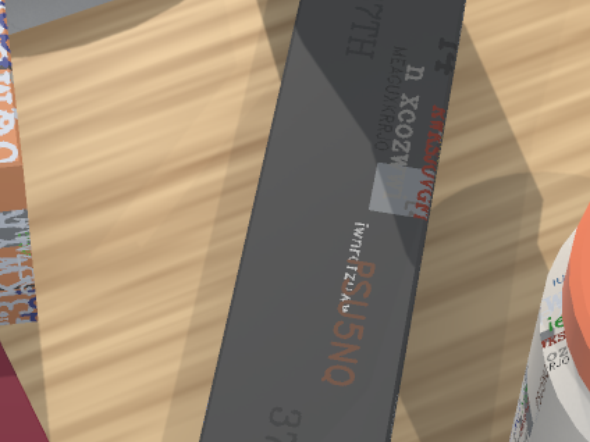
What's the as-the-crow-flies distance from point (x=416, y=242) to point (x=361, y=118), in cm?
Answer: It's about 4 cm.
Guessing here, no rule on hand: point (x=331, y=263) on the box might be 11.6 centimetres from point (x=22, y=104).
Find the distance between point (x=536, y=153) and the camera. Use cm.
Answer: Maybe 61.4 cm.
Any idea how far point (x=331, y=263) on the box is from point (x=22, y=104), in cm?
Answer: It's about 11.8 cm.
